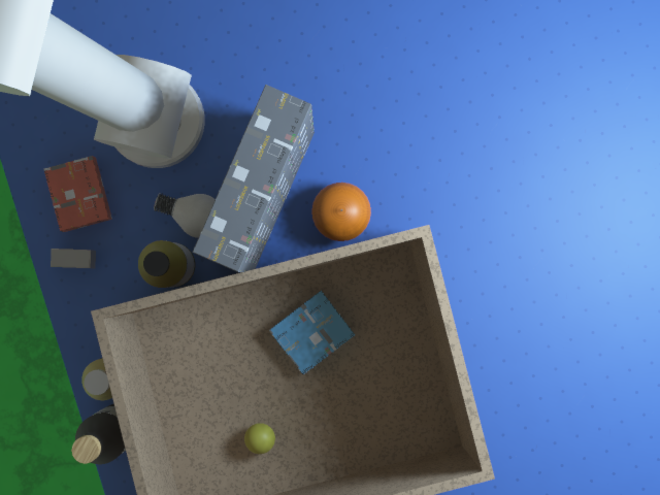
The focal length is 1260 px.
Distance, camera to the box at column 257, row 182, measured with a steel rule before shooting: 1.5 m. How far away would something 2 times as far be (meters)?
Going by the figure you gave, it's 3 m.
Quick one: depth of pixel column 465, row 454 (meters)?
Depth: 1.72 m.
